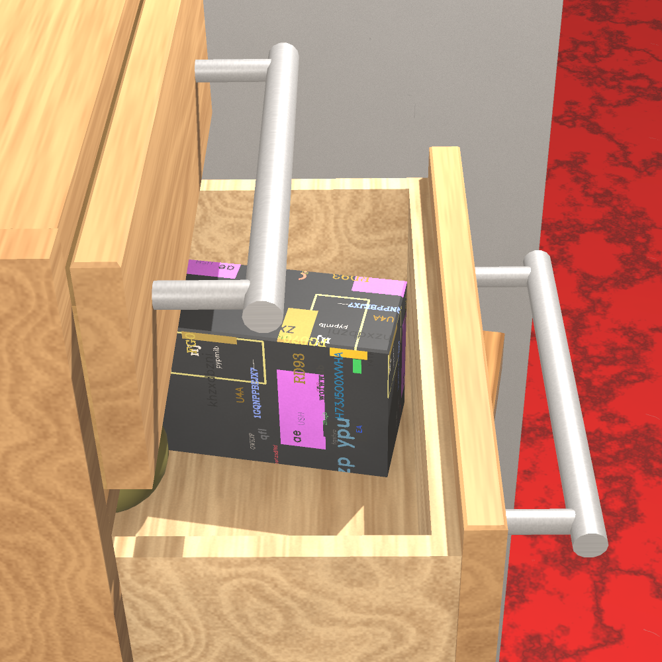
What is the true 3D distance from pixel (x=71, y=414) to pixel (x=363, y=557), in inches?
4 inches

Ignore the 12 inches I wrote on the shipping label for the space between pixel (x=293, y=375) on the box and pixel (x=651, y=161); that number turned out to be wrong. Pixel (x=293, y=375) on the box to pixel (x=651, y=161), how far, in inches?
72.4 inches

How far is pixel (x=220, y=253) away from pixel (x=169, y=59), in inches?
6.2 inches

